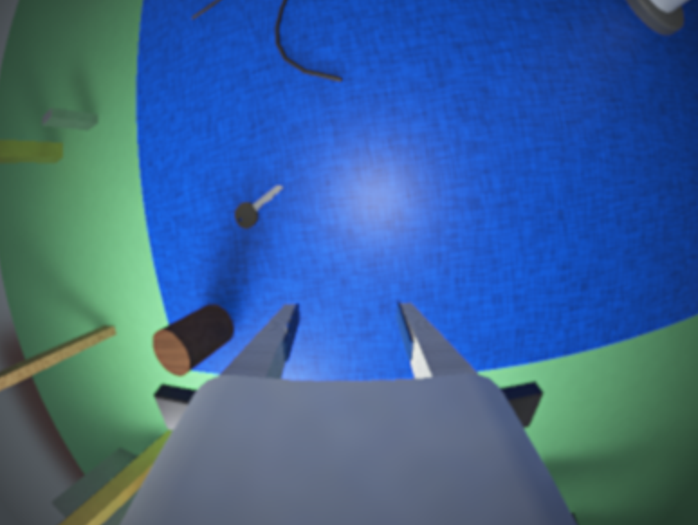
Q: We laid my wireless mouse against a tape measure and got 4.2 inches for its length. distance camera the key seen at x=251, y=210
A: 10.9 inches
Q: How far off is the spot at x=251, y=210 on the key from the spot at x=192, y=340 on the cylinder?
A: 5.2 inches
